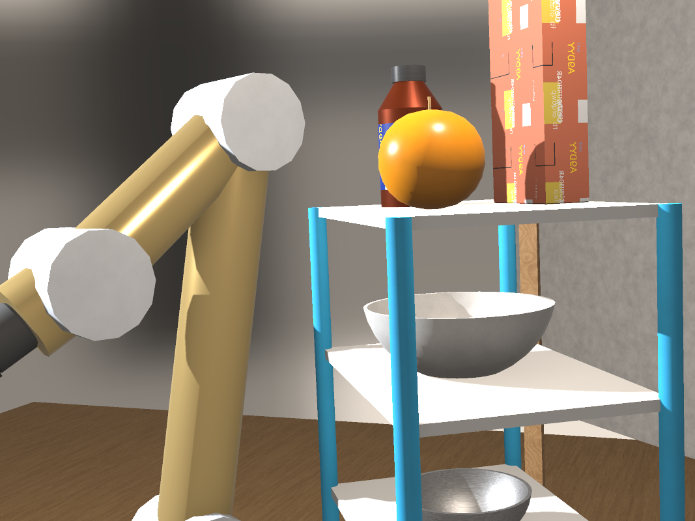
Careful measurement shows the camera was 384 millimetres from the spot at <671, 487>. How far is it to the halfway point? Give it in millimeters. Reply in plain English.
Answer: That would be 192 millimetres.
